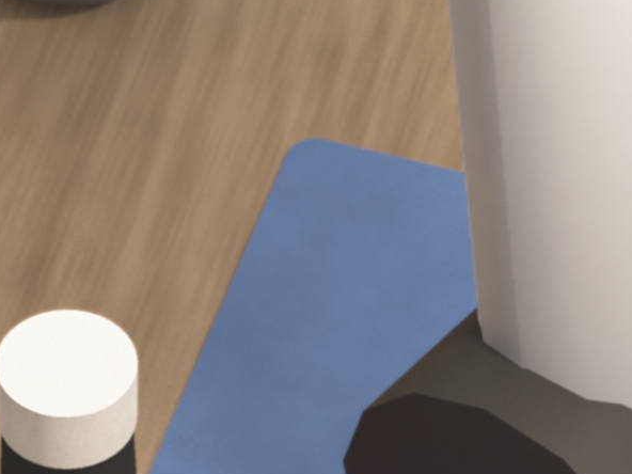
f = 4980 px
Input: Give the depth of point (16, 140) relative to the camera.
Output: 151.8 cm
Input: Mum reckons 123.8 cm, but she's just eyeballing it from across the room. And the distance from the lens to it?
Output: 151.8 cm
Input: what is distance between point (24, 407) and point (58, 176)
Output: 46.2 cm
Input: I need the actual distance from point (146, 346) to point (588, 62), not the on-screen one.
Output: 42.1 cm
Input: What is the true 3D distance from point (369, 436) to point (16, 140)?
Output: 37.6 cm
